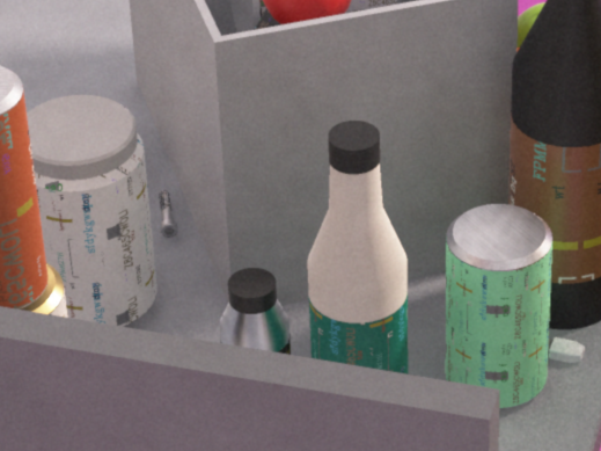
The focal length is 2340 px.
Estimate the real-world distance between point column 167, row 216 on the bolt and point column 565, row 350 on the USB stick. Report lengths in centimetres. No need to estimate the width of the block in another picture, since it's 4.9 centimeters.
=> 31.1
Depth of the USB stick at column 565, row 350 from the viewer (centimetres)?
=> 153.5
